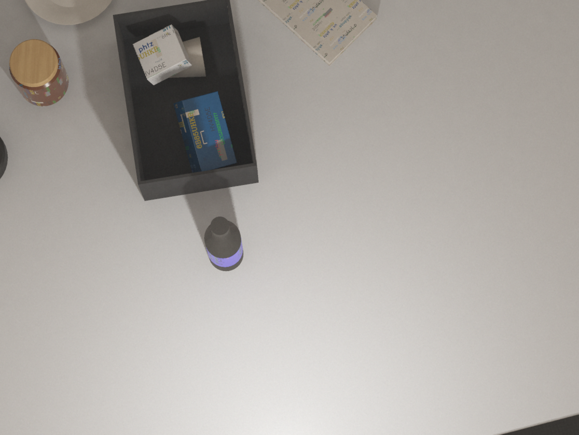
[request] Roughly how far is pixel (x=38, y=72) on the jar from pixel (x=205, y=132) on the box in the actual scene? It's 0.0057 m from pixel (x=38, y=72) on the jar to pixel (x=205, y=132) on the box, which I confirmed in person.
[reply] Roughly 0.3 m. The 0.0057 m figure must have the wrong number or unit.
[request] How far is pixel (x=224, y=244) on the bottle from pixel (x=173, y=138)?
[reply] approx. 0.29 m
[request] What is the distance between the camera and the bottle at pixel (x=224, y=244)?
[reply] approx. 2.61 m
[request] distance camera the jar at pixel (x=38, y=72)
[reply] approx. 2.72 m
